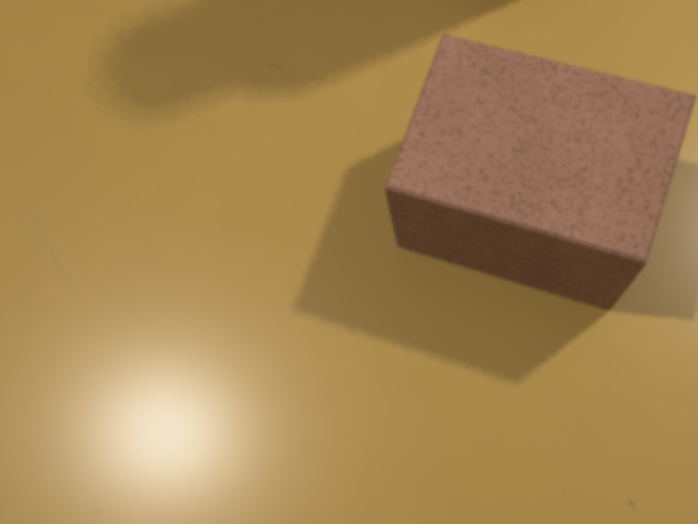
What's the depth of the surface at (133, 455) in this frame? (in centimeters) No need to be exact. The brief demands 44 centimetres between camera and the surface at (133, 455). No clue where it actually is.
Relative to the camera, the surface at (133, 455) sits at a depth of 22 centimetres.
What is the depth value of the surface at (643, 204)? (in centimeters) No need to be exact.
The depth of the surface at (643, 204) is 18 centimetres.
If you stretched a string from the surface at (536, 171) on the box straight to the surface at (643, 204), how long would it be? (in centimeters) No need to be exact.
Straight-line distance, the surface at (536, 171) on the box to the surface at (643, 204): 3 centimetres.
